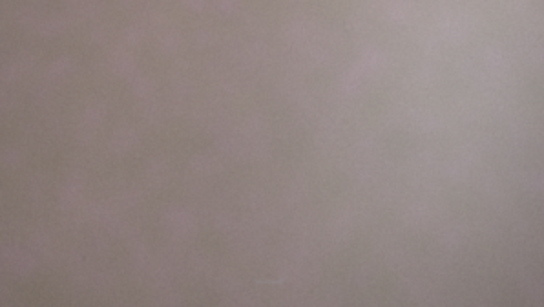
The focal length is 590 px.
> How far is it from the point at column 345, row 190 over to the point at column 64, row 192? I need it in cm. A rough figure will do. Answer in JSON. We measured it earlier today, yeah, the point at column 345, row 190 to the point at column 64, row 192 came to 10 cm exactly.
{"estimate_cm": 10}
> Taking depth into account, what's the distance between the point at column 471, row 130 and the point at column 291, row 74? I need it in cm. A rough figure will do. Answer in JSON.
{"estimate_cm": 7}
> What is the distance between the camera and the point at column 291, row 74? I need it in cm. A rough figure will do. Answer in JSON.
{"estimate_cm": 23}
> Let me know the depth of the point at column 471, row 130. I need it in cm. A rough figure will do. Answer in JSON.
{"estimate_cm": 21}
